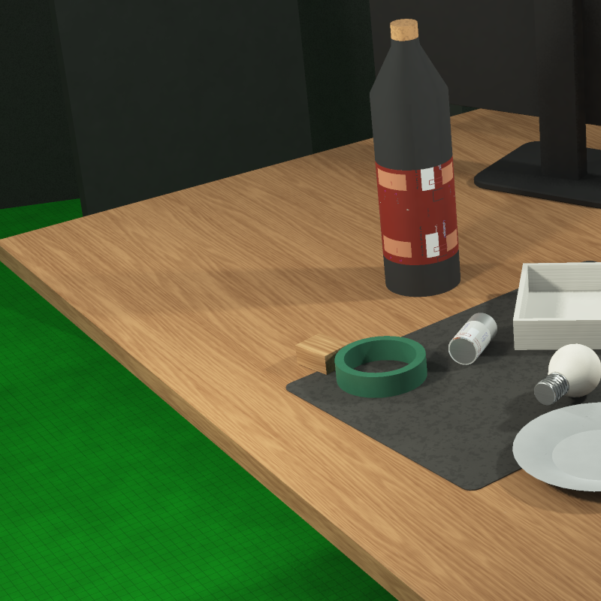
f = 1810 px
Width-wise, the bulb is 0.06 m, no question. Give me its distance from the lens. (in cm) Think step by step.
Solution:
Physical size = 6.0 cm (given)
Edges: (542, 379), (600, 363)
Apparent size = √((600 − 542)² + (379 − 363)²) = 60 px
Depth = focal length × physical size / apparent size = 1810 × 6.0 / 60 = 181.0 cm
